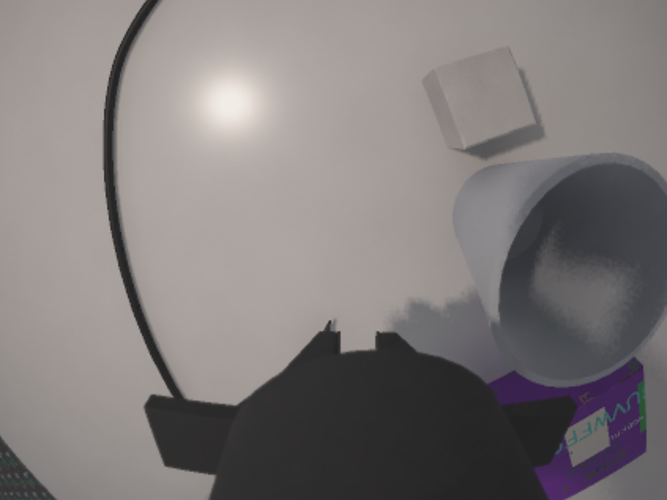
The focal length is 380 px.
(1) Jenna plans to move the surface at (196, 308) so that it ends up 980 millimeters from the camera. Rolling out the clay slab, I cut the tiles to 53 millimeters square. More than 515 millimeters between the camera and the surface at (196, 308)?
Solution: no
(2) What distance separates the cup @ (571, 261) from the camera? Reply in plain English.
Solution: About 155 millimeters from the camera.
